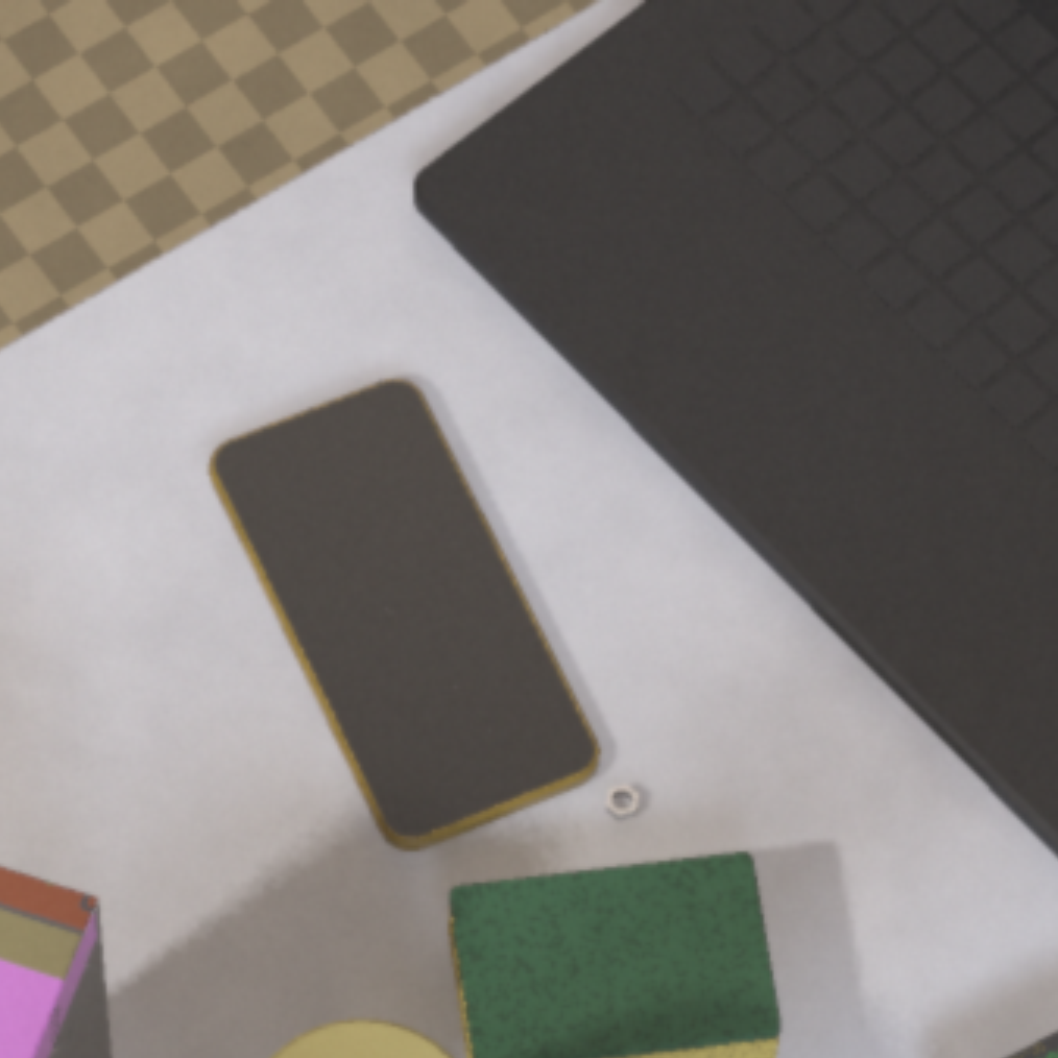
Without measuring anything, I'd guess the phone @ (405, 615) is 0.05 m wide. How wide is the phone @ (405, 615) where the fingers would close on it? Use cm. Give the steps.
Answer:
Depth: about 212.2 cm
Endpoints: (297, 666), (505, 562)
Apparent size = sqrt((505 - 297)^2 + (666 - 562)^2) = 233 px
Focal length: about 6650 px
True size = depth * apparent size / focal length = 212.2 * 233 / 6650 = 7.4 cm
